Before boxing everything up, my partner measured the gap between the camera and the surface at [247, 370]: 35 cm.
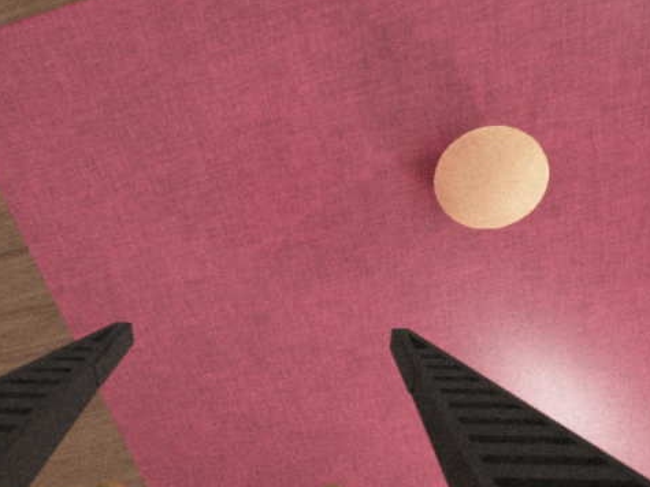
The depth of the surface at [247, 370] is 35 cm.
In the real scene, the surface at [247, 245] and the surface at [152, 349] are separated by 13.8 cm, point to point.
